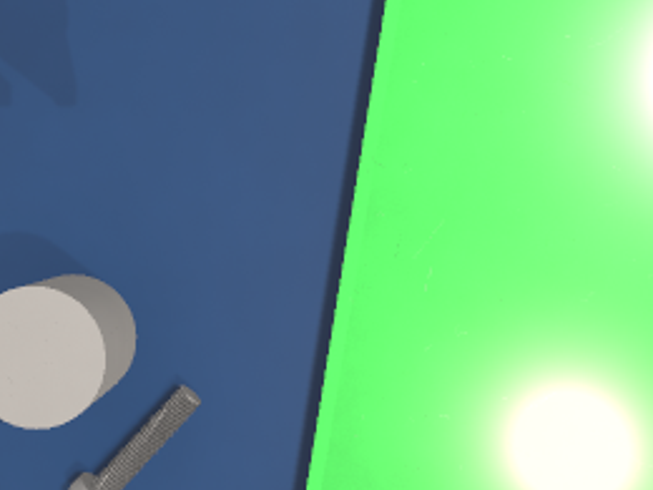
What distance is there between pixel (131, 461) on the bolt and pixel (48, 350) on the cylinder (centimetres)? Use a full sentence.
A straight line from pixel (131, 461) on the bolt to pixel (48, 350) on the cylinder would be 6.2 centimetres long.
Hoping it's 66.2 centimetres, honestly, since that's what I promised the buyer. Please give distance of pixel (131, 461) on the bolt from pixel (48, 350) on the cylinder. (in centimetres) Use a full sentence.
Going straight from pixel (131, 461) on the bolt to pixel (48, 350) on the cylinder covers 6.2 centimetres.
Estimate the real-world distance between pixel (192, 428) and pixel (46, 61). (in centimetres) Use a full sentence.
The segment joining pixel (192, 428) and pixel (46, 61) has a length of 14.2 centimetres.
